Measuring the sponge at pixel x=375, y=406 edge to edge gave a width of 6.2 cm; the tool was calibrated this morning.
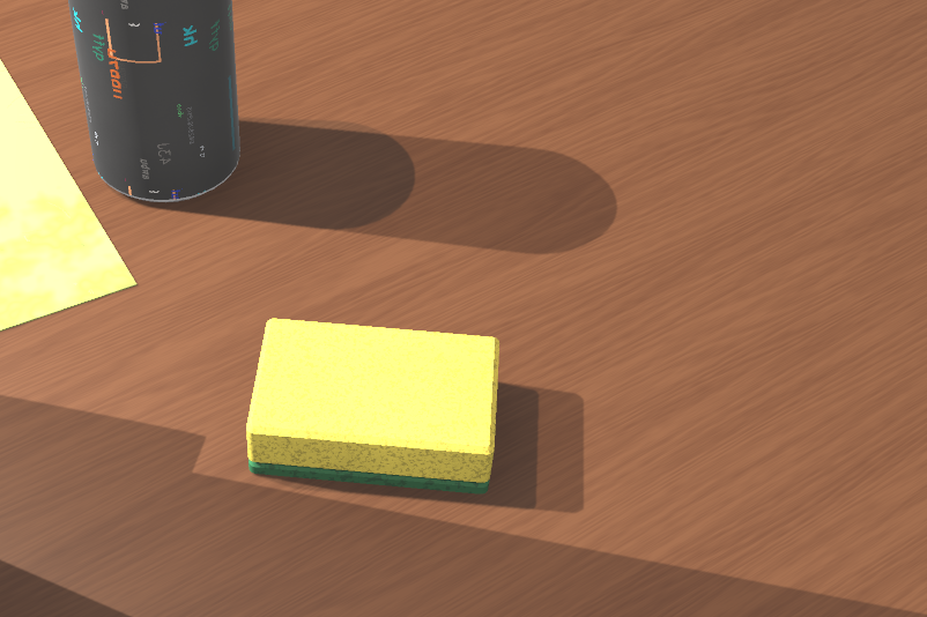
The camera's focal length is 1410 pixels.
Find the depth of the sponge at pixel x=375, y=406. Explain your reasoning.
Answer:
Real size ≈ 6.2 cm (your figure)
Edge pixels: (366, 483), (380, 327)
Size in the image = sqrt((380 - 366)^2 + (483 - 327)^2) = 157 px
Depth = focal length * real size / size in the image = 1410 * 6.2 / 157 = 55.7 cm
